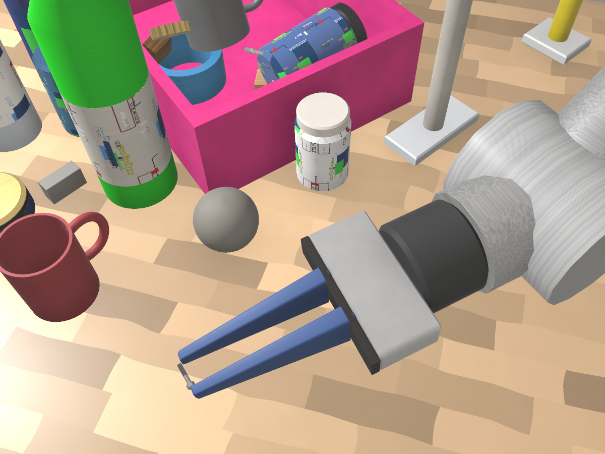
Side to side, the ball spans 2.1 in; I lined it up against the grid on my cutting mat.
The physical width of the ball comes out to 2.1 in.
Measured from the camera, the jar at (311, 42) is 22 in away.
